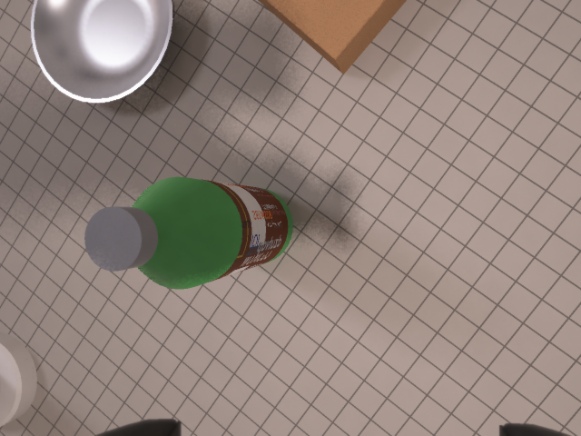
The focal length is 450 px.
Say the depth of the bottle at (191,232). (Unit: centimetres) 24.1cm
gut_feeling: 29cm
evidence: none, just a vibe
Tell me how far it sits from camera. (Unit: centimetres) 24.1cm
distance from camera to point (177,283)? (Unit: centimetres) 26cm
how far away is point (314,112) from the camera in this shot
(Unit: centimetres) 37.6cm
